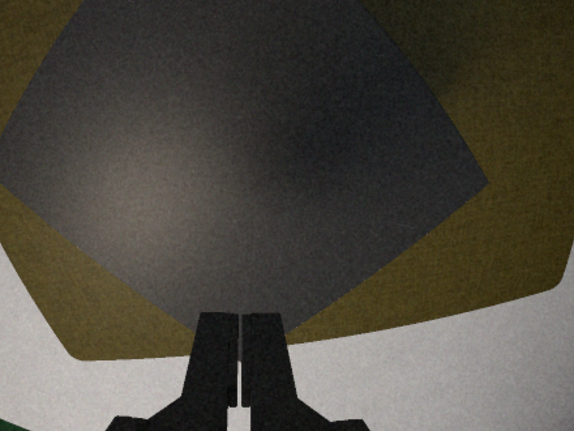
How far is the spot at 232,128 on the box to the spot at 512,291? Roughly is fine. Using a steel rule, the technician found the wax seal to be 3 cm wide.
Approximately 28 cm.
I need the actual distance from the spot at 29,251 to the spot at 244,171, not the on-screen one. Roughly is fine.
Approximately 21 cm.
